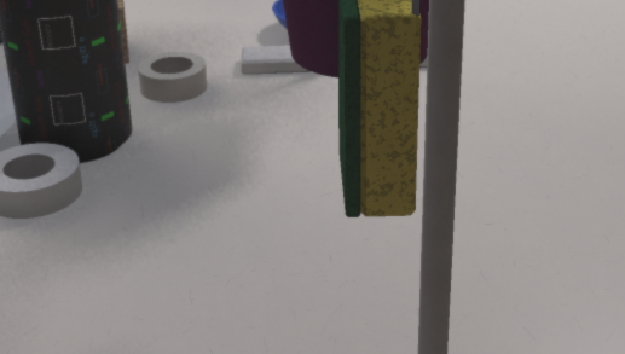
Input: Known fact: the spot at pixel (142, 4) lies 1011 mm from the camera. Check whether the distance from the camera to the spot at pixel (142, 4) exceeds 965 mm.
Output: Yes.
